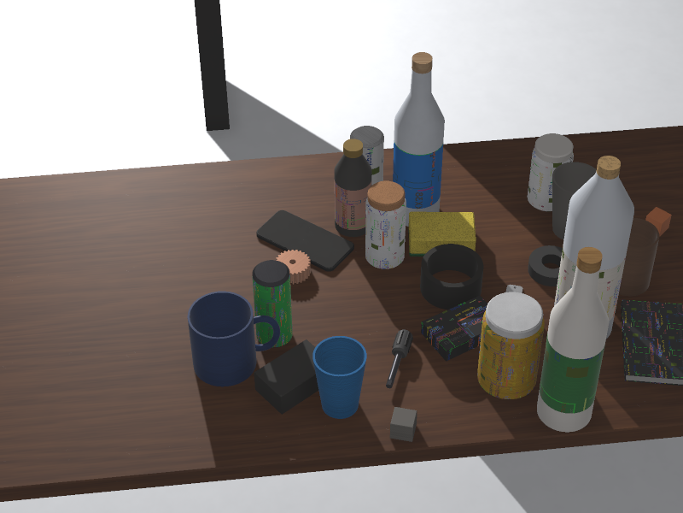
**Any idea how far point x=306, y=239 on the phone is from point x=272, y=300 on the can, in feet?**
around 0.8 ft

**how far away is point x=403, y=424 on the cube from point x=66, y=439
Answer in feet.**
around 1.5 ft

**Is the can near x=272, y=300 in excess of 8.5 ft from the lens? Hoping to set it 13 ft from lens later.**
nope

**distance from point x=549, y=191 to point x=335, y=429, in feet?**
around 1.8 ft

